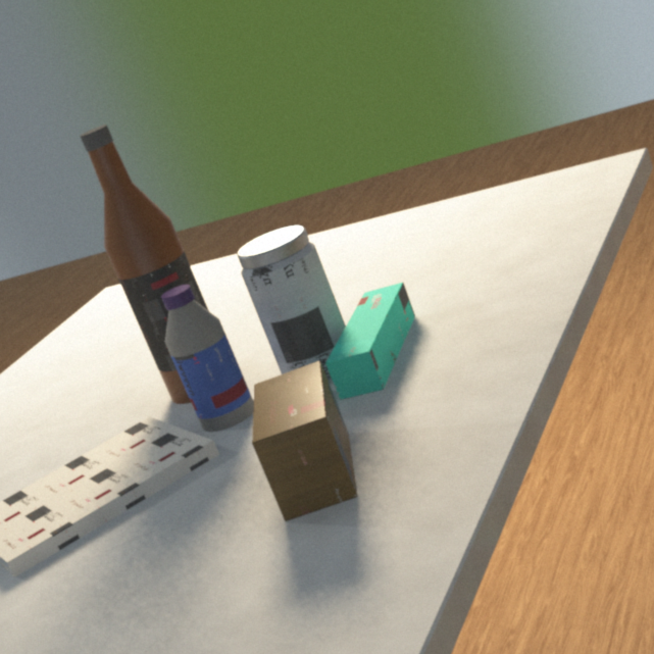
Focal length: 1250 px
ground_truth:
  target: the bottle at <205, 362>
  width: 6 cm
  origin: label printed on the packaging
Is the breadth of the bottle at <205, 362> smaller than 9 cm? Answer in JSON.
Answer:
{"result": true}
